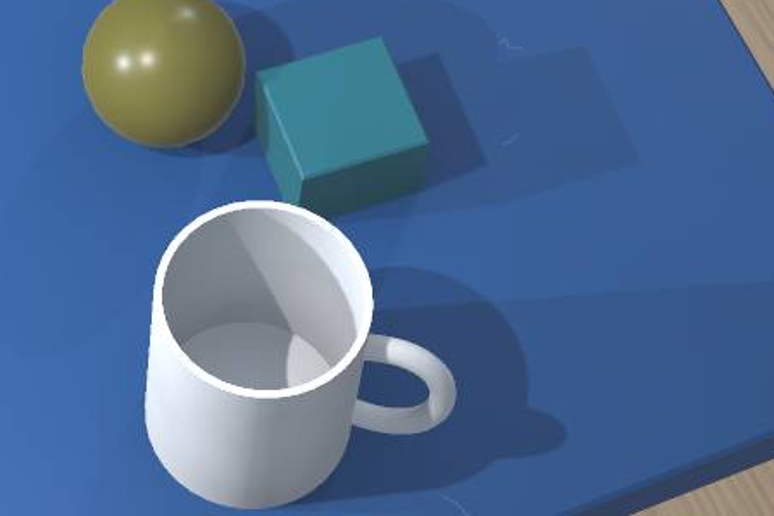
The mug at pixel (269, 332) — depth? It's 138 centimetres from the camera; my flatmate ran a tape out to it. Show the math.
Depth = 138.0 cm (given)
So the depth is 138.0 cm.
